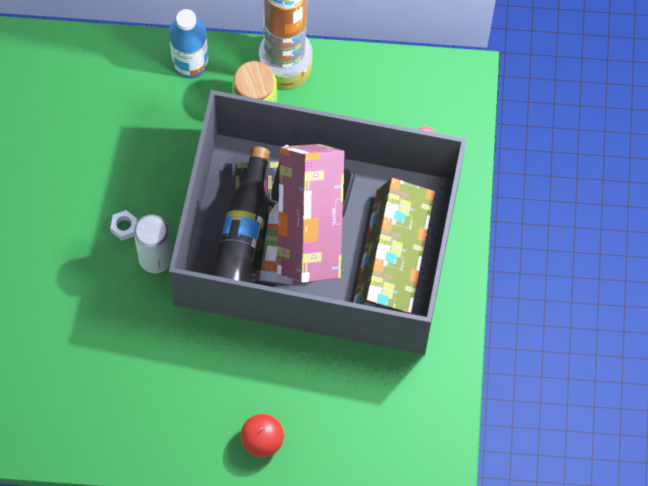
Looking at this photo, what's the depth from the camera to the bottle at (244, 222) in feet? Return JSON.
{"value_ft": 13}
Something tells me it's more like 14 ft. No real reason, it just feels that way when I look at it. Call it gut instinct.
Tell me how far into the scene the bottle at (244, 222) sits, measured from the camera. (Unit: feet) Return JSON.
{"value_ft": 13}
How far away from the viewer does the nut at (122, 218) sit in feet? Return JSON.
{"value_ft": 13.3}
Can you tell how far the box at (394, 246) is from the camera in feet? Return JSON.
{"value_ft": 13}
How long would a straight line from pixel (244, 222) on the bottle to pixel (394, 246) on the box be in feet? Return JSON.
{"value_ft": 0.8}
